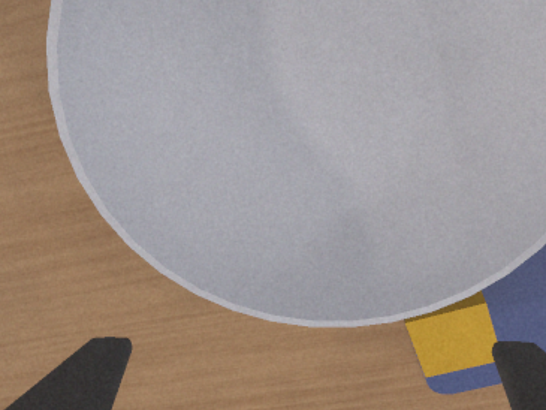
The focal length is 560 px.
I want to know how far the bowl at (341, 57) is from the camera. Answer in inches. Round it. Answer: 8 inches
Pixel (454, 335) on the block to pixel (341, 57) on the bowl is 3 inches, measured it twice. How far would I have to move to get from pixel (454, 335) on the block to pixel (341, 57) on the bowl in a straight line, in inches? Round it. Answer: 3 inches
